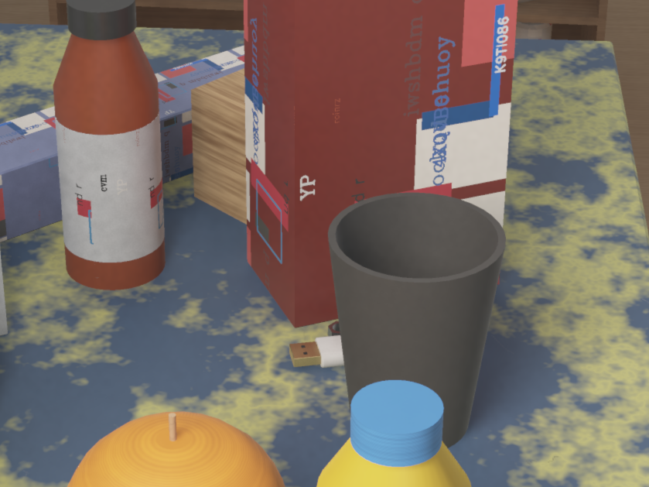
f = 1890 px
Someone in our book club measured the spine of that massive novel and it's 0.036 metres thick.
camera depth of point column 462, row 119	0.829 metres
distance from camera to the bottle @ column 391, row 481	0.607 metres
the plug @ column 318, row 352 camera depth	0.823 metres
